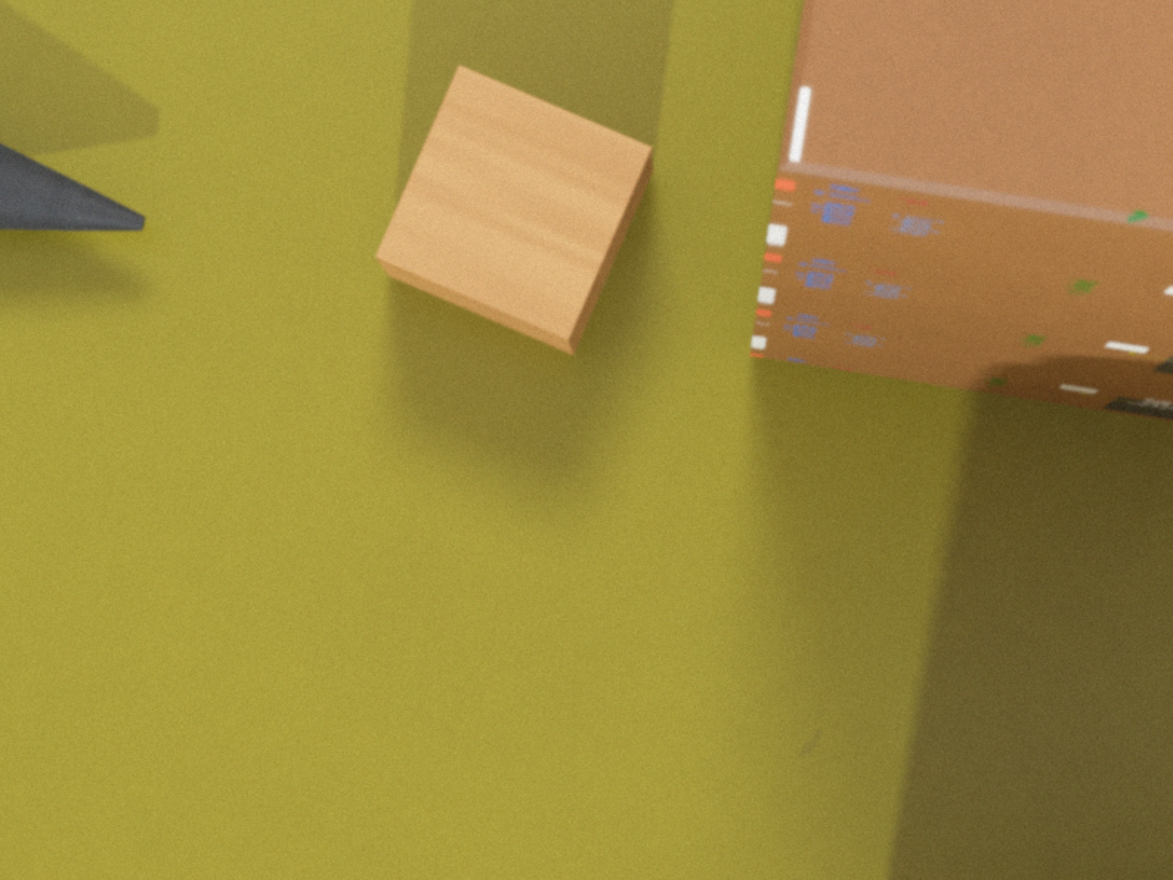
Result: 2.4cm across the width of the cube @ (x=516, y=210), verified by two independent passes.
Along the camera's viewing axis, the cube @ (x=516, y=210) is 55.1cm out.
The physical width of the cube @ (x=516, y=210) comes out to 2.4cm.
